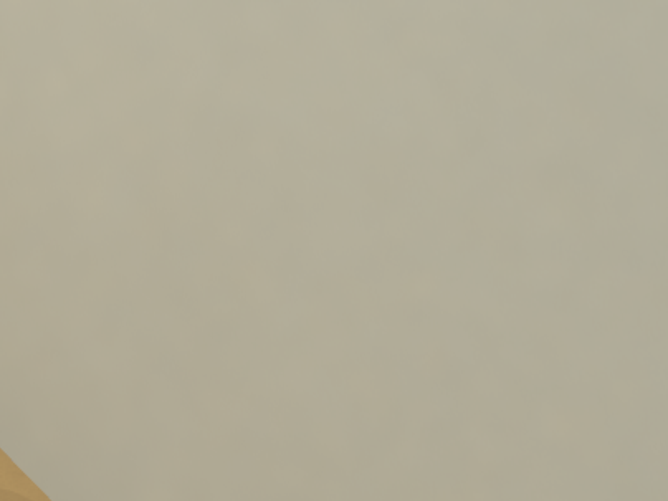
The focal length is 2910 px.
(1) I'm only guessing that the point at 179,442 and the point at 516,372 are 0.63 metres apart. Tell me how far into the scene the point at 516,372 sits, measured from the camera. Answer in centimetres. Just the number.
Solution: 42.4
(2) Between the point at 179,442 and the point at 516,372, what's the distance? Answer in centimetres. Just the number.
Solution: 11.3
